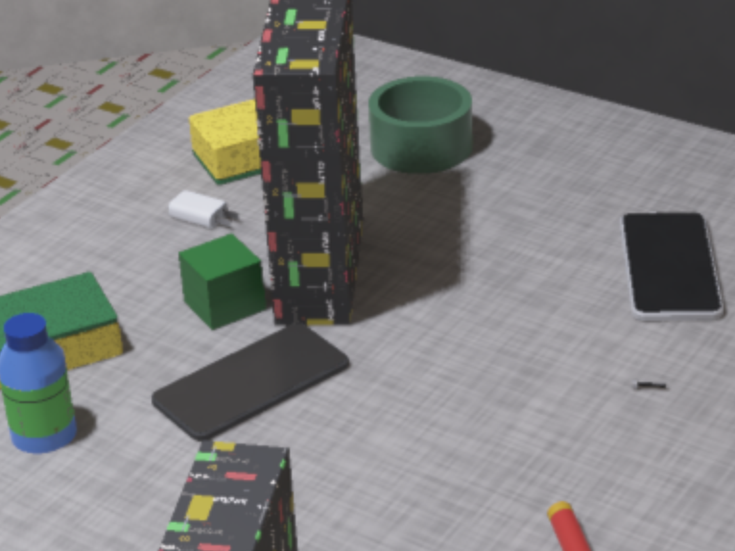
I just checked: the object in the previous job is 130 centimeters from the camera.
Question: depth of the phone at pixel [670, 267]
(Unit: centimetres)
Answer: 158

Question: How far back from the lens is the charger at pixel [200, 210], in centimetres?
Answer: 167

